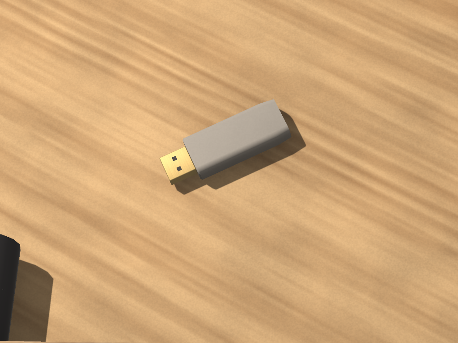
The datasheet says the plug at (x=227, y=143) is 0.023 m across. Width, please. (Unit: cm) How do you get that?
Actual size ≈ 2.3 cm, as given
No estimate is needed, so the answer is 2.3 cm.
